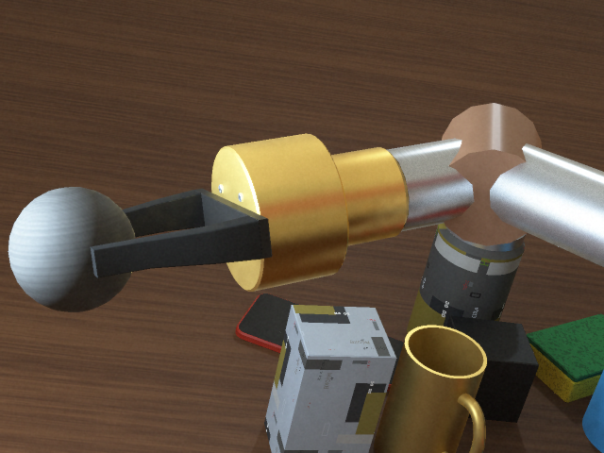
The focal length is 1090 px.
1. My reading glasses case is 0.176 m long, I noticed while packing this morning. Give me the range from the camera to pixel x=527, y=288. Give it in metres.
~1.202 m.
